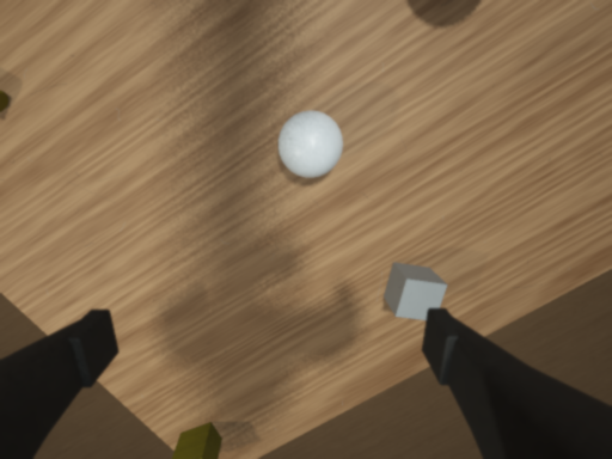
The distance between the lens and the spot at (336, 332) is 28.1 centimeters.
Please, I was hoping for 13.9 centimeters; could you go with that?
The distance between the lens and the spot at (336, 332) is 28.1 centimeters.
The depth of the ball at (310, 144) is 18.9 centimeters.
